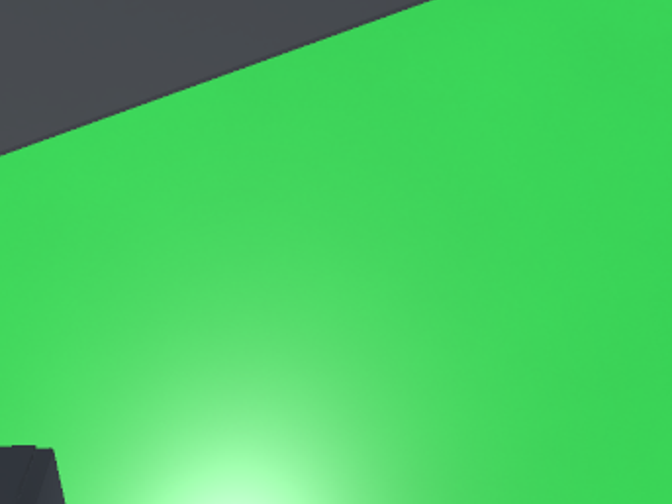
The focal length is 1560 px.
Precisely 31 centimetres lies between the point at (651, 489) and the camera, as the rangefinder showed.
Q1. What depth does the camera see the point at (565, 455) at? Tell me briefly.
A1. The camera is 30.7 centimetres from the point at (565, 455).

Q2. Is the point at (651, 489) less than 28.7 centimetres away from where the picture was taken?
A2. No.

